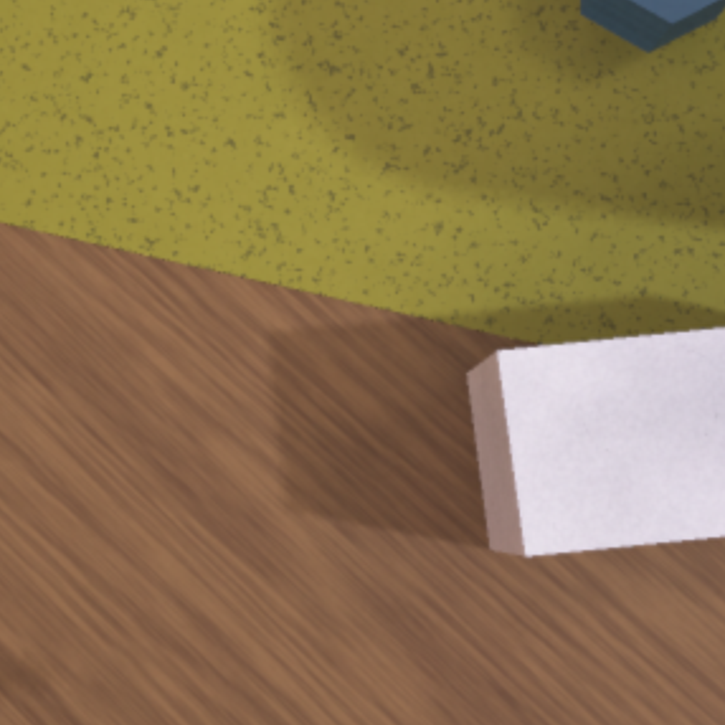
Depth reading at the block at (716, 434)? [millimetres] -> 181 mm, roughly.
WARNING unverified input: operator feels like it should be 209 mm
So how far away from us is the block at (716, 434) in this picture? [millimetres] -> The block at (716, 434) sits about 181 mm away.
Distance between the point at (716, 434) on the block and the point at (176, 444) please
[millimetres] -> That's roughly 90 mm.
